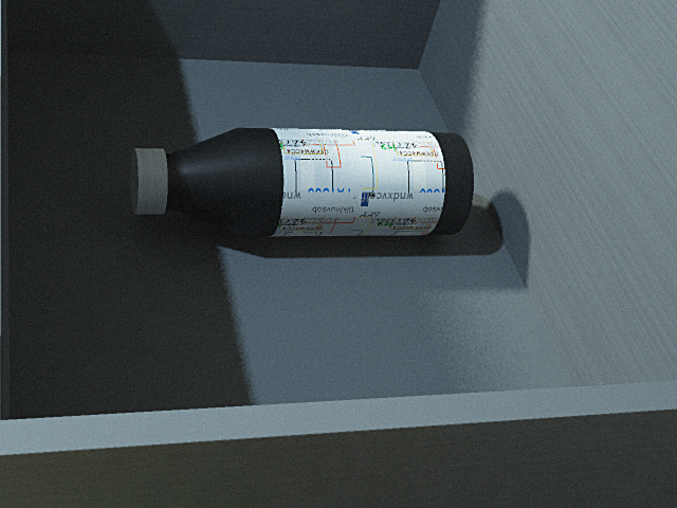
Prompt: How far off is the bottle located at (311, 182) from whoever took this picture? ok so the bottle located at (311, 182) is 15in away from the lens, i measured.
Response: 15in, going by the figure you gave.

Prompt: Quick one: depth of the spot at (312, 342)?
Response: 14.6in from the camera.

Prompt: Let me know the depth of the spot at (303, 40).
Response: The depth is 19.5in.

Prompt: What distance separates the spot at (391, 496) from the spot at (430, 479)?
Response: It comes to 0.3in.

